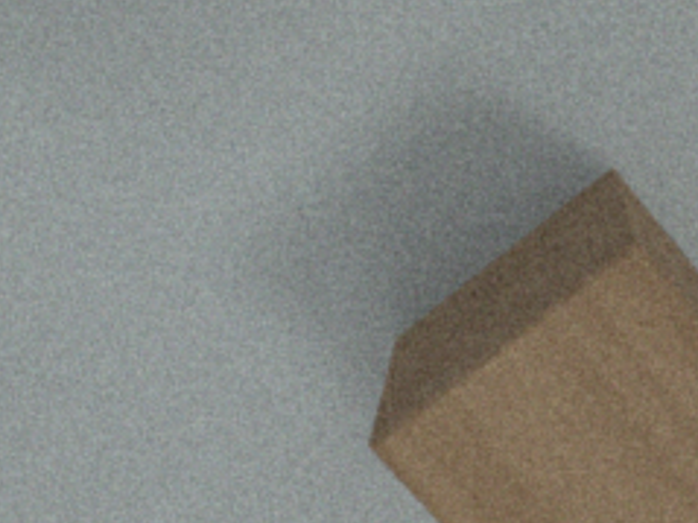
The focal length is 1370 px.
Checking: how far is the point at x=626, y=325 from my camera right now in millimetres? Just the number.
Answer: 213
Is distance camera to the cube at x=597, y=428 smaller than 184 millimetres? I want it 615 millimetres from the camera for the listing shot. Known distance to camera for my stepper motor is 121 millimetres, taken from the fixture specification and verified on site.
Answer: no
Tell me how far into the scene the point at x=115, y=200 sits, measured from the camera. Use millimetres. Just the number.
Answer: 275
